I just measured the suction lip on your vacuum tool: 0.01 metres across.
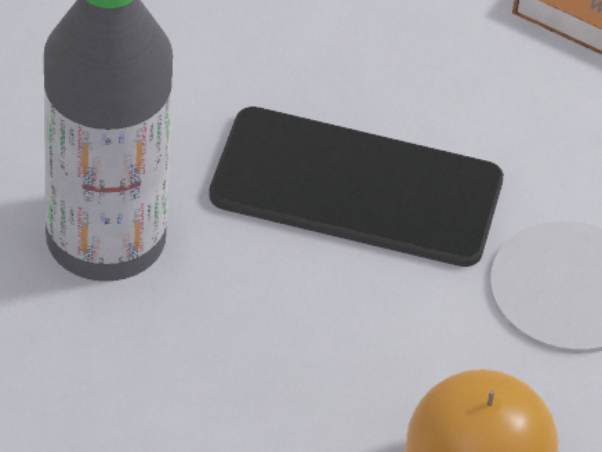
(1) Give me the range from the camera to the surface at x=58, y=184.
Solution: 1.47 metres
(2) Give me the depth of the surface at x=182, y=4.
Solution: 1.65 metres
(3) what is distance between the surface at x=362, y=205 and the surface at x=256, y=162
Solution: 0.06 metres
